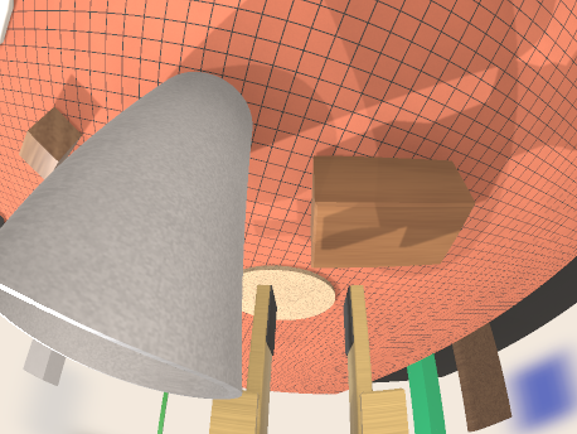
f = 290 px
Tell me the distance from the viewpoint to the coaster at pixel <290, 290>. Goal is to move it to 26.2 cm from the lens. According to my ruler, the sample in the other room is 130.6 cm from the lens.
Approx. 24.6 cm
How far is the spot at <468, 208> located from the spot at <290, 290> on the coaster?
Approx. 16.5 cm
